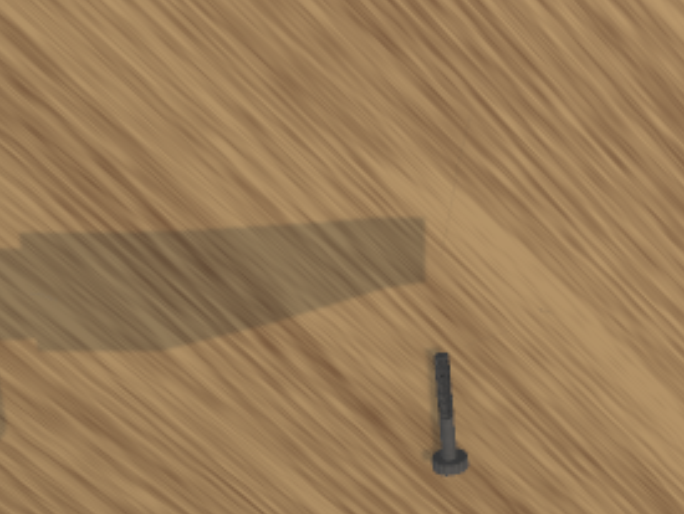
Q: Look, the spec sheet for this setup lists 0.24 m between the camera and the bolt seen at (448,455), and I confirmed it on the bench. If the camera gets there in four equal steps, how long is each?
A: 0.06 m
